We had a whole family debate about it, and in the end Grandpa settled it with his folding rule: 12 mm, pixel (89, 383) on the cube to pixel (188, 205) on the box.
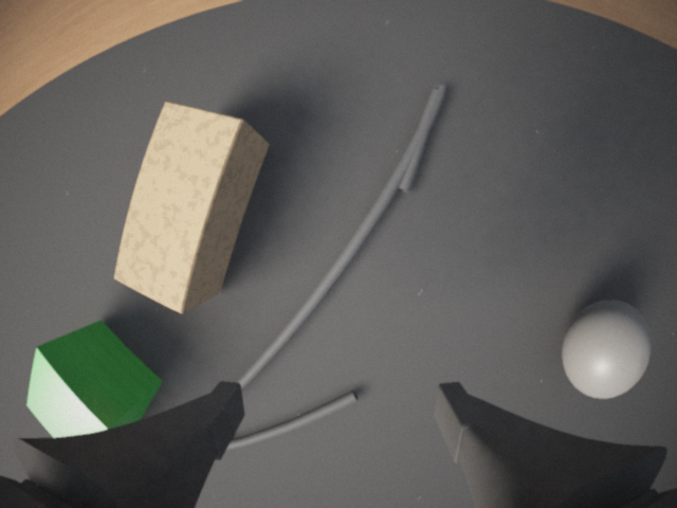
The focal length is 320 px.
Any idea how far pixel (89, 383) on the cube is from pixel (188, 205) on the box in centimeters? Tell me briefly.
12 mm can't be right. It looks like about 12 centimeters.

